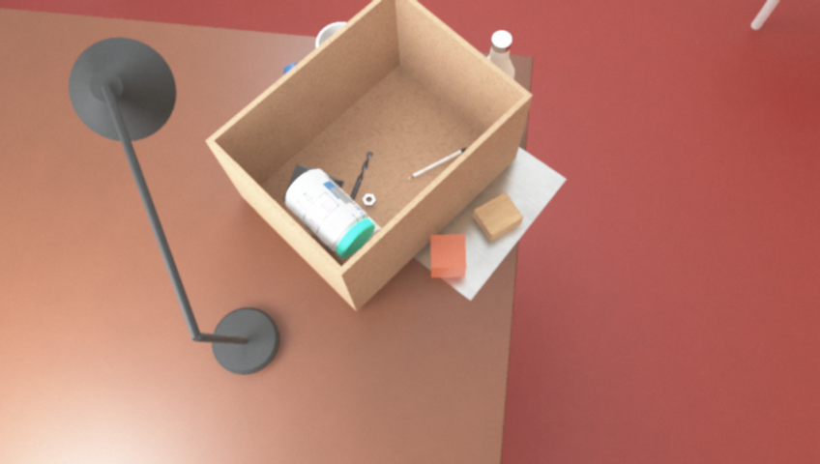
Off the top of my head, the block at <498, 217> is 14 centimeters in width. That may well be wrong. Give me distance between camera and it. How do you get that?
Actual span ≈ 6.9 cm
Edge pixels: (480, 226), (514, 206)
Apparent span = √((514 − 480)² + (226 − 206)²) = 39 px
Focal length ≈ 700 px
Depth = focal length × actual span ÷ apparent span = 700 × 6.9 ÷ 39 = 123.8 cm
